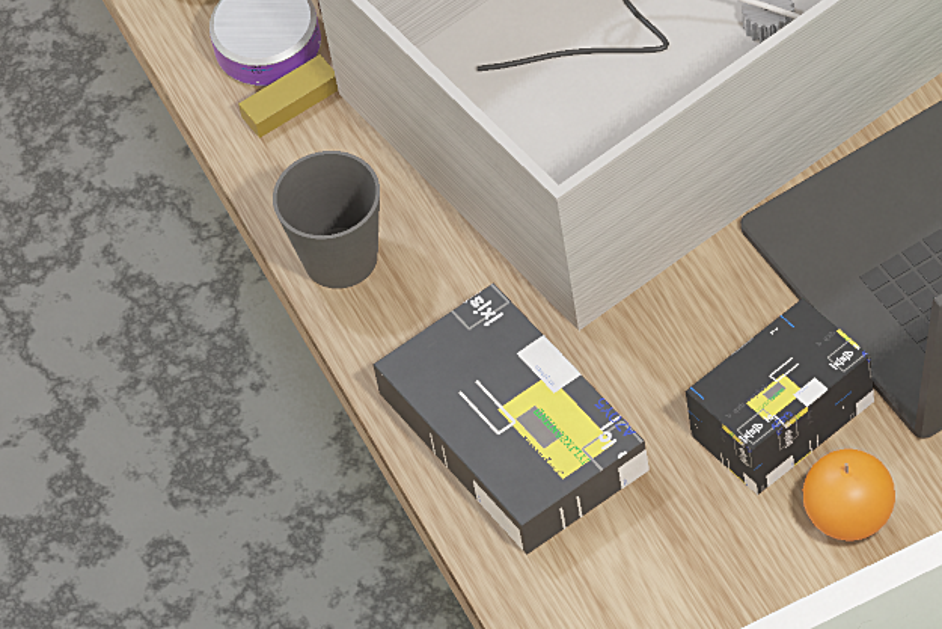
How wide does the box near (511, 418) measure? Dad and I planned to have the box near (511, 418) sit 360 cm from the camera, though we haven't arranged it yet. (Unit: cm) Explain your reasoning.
Distance ≈ 363.8 cm
Endpoints: (451, 471), (568, 363)
Apparent size = √((568 − 451)² + (471 − 363)²) = 159 px
Focal length ≈ 4970 px
Physical size = distance × apparent size / focal length = 363.8 × 159 / 4970 = 11.6 cm
